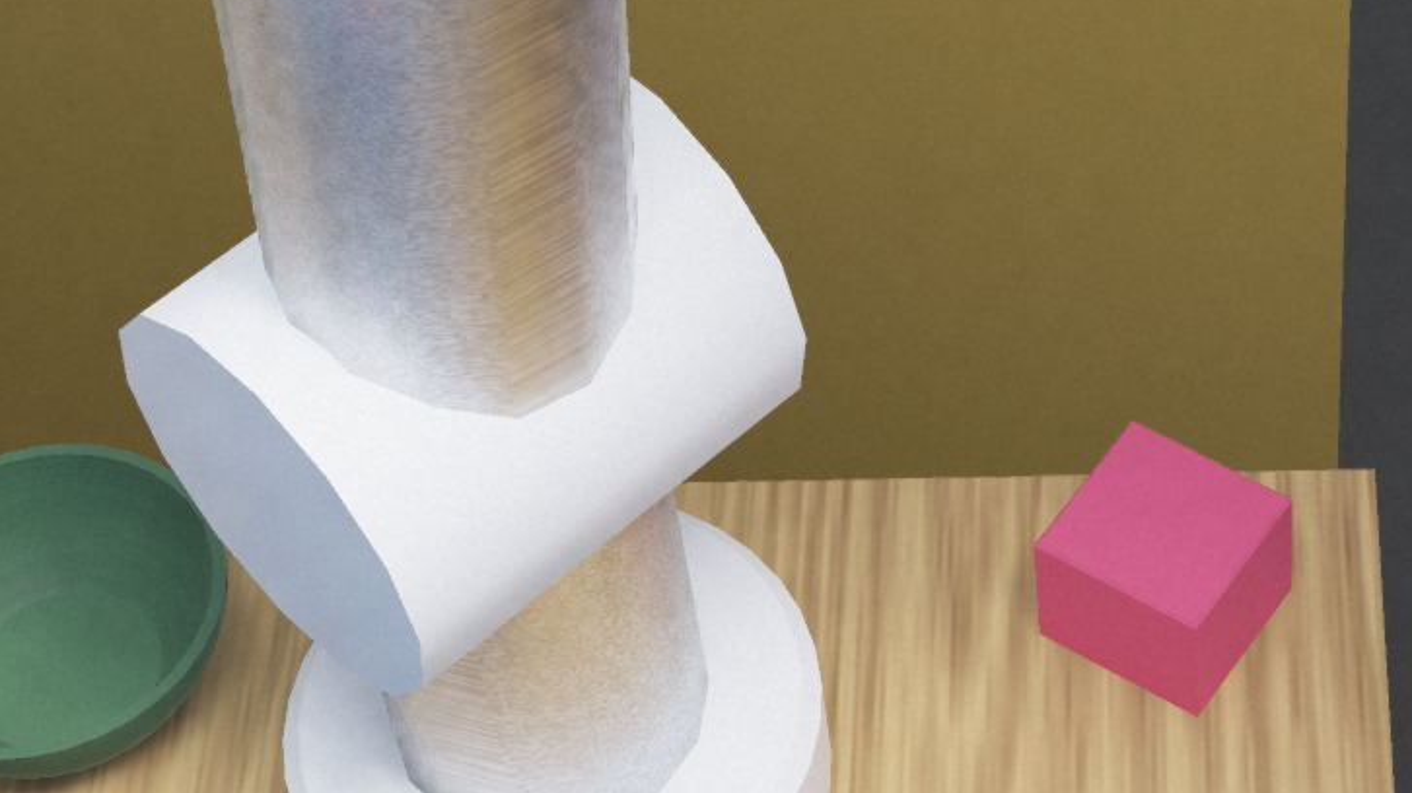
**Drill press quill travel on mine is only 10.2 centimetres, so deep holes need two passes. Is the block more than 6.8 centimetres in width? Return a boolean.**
false

